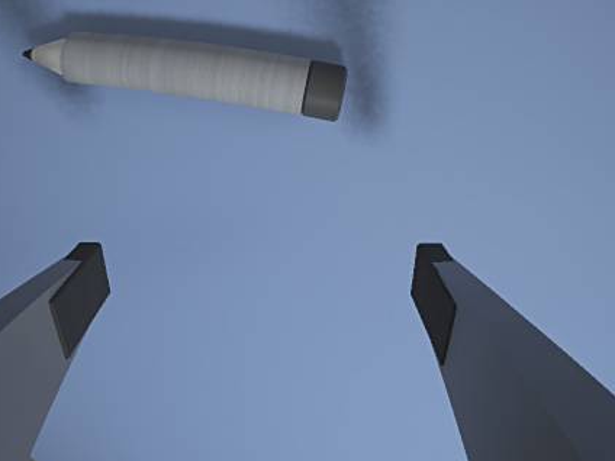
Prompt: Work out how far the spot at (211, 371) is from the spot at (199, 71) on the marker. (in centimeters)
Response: 19.1 centimeters.

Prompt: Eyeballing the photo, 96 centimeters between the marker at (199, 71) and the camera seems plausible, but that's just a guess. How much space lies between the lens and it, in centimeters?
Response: 13 centimeters.

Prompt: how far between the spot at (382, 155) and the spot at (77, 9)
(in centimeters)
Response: 12.6 centimeters.

